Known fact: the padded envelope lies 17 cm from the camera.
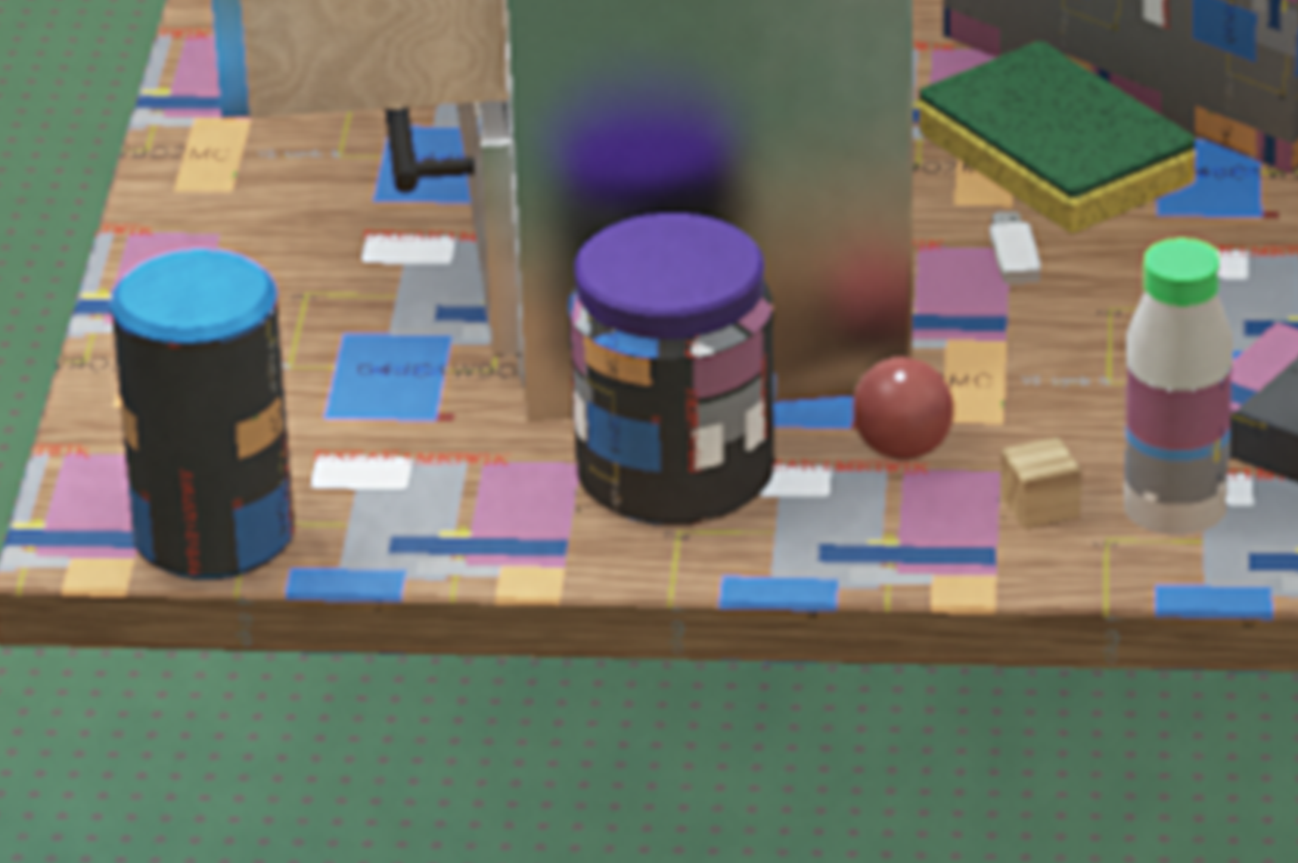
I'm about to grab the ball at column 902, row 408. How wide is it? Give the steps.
Depth: about 232.8 cm
Opposite edges: (852, 408), (951, 408)
Size in pixels = 951 - 852 = 99 px
Focal length: about 5640 px
Physical size = depth * size in pixels / focal length = 232.8 * 99 / 5640 = 4.1 cm
